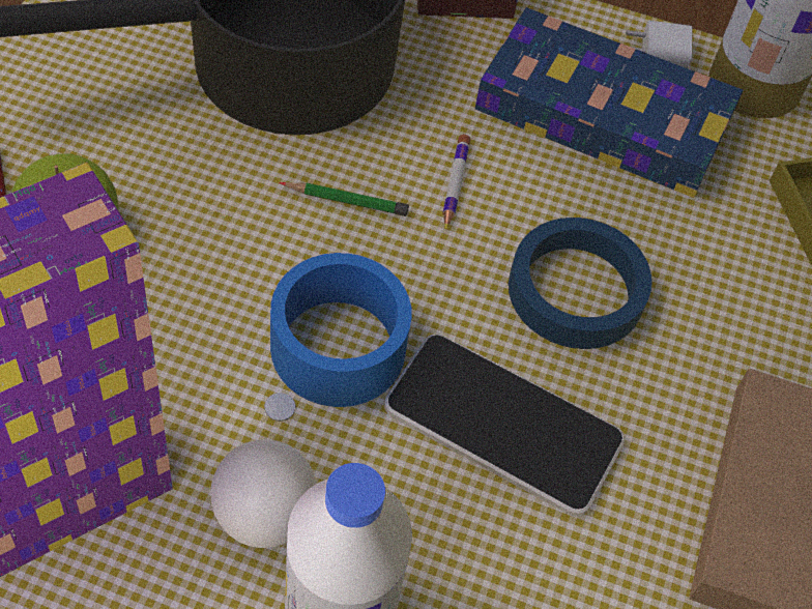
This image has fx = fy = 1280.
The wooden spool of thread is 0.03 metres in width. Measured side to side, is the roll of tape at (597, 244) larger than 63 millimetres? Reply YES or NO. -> YES
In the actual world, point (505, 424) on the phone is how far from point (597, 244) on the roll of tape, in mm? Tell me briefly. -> About 168 millimetres, straight-line.
